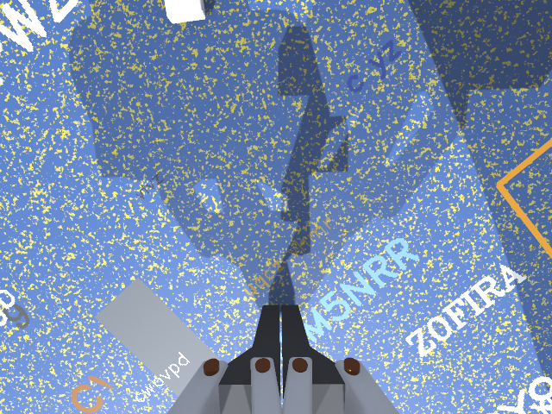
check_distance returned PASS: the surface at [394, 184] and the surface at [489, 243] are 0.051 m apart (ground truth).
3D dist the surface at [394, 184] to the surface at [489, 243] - 0.051 m.
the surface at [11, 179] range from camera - 0.096 m.
